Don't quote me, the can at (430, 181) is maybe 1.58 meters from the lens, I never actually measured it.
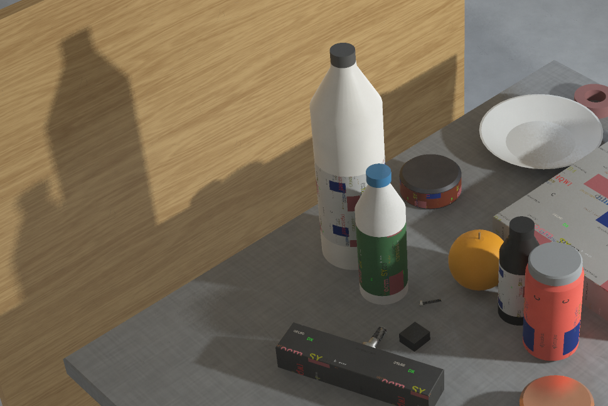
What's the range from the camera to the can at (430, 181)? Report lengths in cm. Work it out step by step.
Actual size: about 8.3 cm
Edge pixels: (400, 181), (461, 181)
Apparent size = 461 - 400 = 61 px
Focal length: about 1370 px
Distance from the camera = focal length * actual size / apparent size = 1370 * 8.3 / 61 = 186.4 cm
